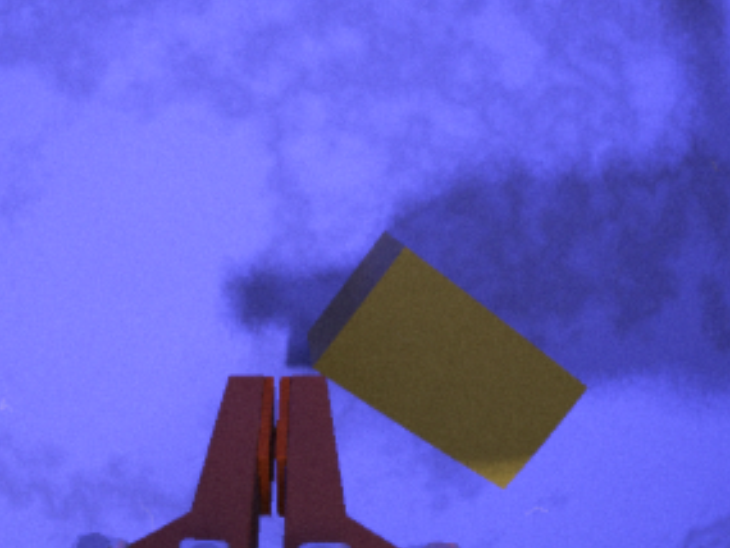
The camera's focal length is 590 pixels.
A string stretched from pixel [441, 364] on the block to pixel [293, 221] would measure 45 millimeters.
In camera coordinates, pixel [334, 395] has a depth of 140 millimeters.
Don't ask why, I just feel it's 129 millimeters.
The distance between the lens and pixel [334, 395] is 140 millimeters.
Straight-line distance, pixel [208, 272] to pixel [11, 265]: 49 millimeters.
